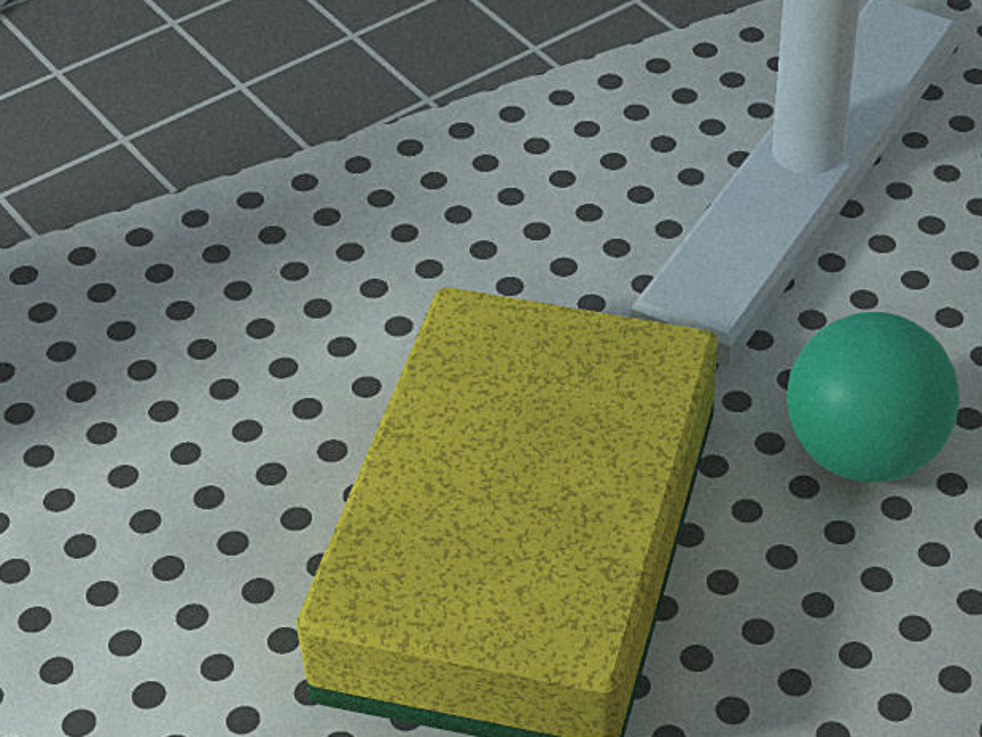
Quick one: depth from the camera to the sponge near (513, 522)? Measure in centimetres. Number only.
48.4
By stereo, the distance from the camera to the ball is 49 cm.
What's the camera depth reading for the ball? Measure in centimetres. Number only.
49
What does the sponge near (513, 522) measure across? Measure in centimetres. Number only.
7.5
